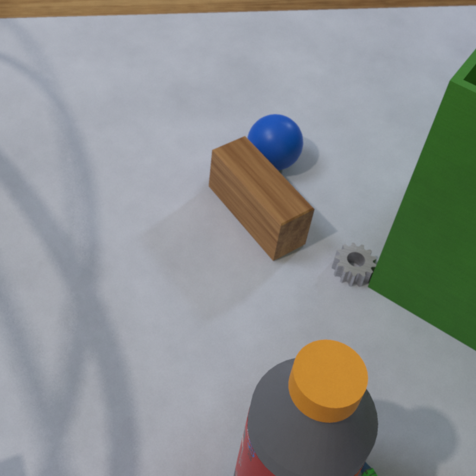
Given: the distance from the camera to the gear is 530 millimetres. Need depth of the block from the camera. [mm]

The camera is 528 millimetres from the block.

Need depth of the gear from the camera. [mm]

It's 530 millimetres away.

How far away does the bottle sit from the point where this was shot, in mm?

The camera is 333 millimetres from the bottle.

